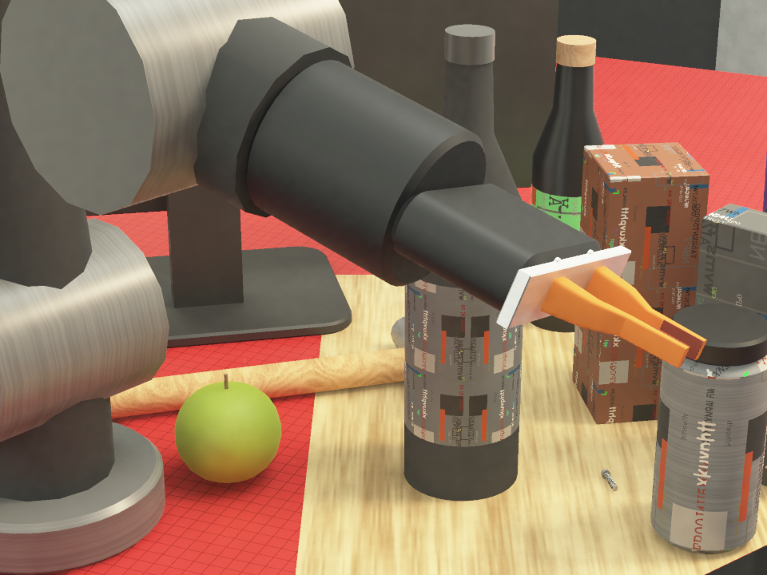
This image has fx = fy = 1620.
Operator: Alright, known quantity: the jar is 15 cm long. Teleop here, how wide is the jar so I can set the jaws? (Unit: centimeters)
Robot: Roughly 6.4 cm.
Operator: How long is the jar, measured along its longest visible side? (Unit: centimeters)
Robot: 15 cm.
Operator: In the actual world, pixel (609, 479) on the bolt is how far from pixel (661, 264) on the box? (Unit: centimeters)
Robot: Roughly 15.1 cm.
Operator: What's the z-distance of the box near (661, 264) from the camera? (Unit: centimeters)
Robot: Roughly 109.6 cm.
